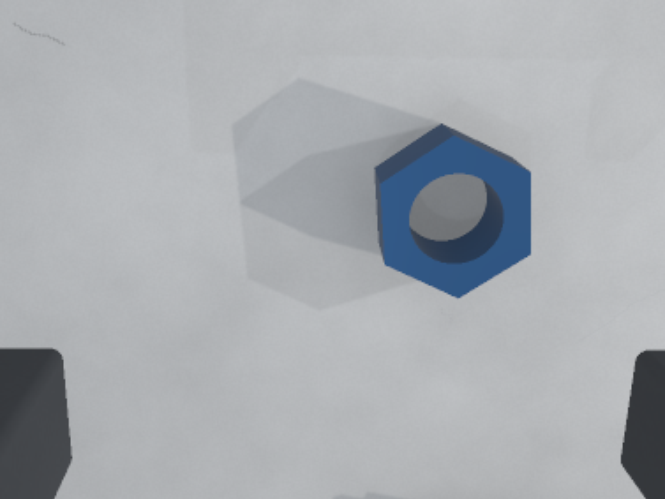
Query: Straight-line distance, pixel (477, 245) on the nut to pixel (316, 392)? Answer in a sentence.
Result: In the real scene, pixel (477, 245) on the nut and pixel (316, 392) are separated by 2.7 inches, point to point.
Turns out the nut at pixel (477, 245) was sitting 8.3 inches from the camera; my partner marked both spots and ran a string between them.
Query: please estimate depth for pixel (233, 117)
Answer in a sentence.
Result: In camera coordinates, pixel (233, 117) has a depth of 8.3 inches.
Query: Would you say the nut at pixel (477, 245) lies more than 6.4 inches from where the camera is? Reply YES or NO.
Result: YES
